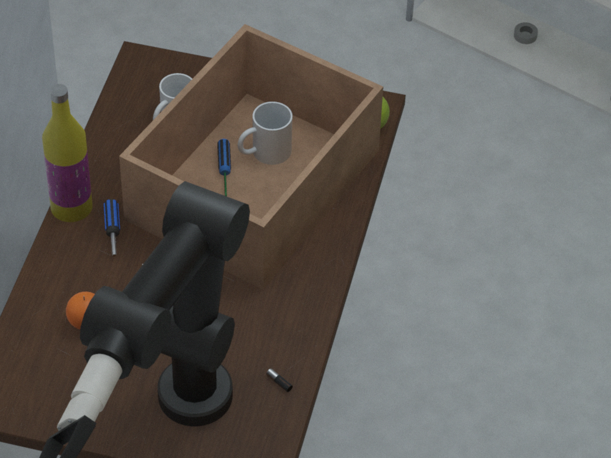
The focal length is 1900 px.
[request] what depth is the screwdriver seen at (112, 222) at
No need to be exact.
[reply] Relative to the camera, the screwdriver seen at (112, 222) sits at a depth of 340 centimeters.
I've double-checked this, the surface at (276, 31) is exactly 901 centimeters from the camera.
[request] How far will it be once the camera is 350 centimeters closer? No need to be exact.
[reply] That would be 551 centimeters.
